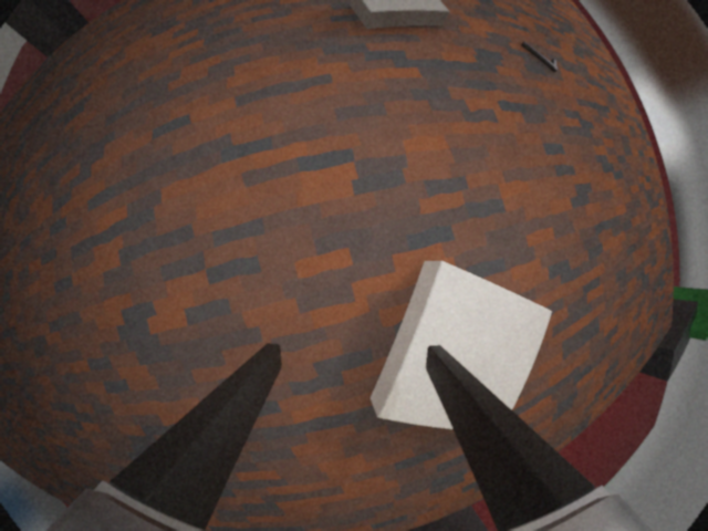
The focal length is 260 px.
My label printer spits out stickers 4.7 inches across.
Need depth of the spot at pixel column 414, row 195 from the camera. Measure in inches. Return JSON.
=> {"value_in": 7.1}
